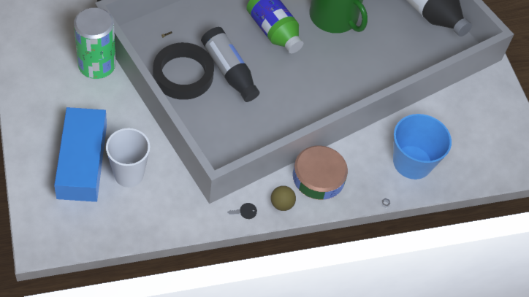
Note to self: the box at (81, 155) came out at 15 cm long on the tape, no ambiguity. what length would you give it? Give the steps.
Physical span: about 15.0 cm (your figure)
So the length is 15.0 cm.
